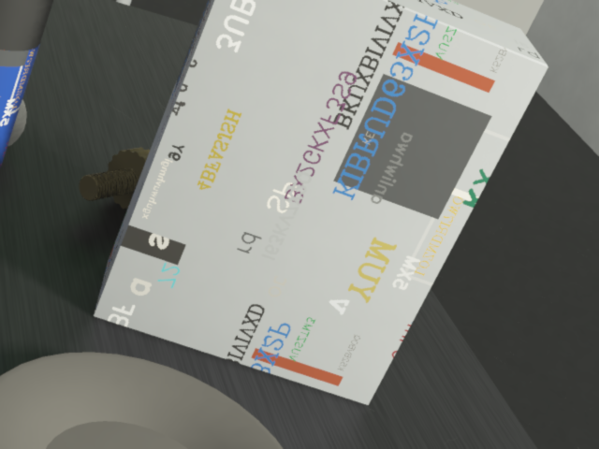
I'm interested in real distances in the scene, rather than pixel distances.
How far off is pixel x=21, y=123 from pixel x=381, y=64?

That's roughly 0.26 m.

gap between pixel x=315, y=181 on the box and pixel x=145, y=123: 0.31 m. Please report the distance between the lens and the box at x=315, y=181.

It's 0.54 m away.

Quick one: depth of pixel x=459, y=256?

3.259 m.

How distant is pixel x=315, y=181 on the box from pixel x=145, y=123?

Straight line: 0.31 m.

